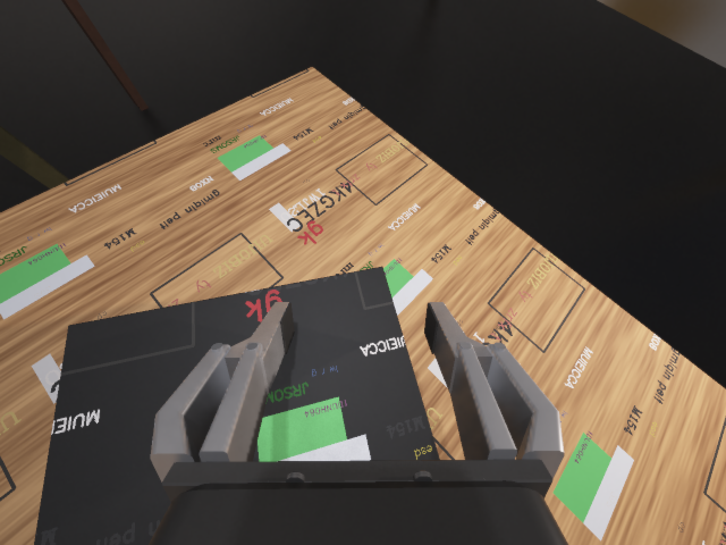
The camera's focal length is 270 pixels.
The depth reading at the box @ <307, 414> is 15.5 centimetres.
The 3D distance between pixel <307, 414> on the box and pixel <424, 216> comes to 24.8 centimetres.
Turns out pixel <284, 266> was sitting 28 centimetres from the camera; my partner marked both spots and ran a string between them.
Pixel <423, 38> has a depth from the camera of 219.3 centimetres.
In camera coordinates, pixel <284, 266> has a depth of 28 centimetres.
